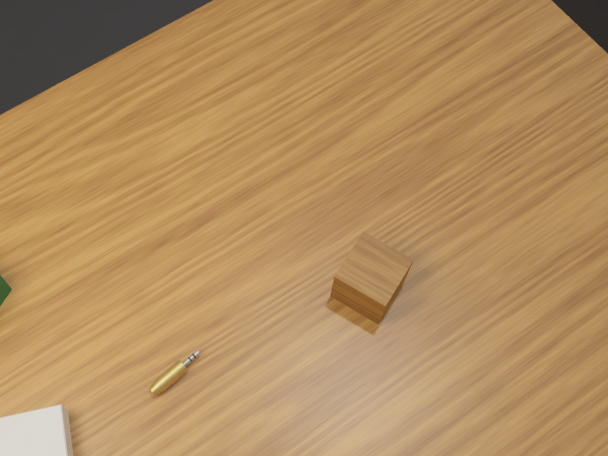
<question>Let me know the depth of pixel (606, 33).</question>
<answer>60.5 inches</answer>
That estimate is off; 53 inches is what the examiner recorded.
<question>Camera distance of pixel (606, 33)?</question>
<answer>53 inches</answer>
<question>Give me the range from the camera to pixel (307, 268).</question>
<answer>20 inches</answer>
